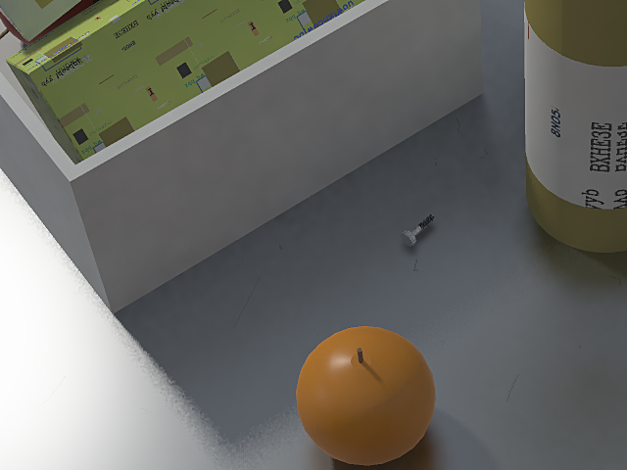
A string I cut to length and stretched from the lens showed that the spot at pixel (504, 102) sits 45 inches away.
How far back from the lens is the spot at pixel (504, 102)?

45 inches.

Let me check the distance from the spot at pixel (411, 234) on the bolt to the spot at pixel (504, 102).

Around 4.7 inches.

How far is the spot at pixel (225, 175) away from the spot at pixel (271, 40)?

Around 3.3 inches.

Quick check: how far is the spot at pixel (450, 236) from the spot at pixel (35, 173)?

Around 9.5 inches.

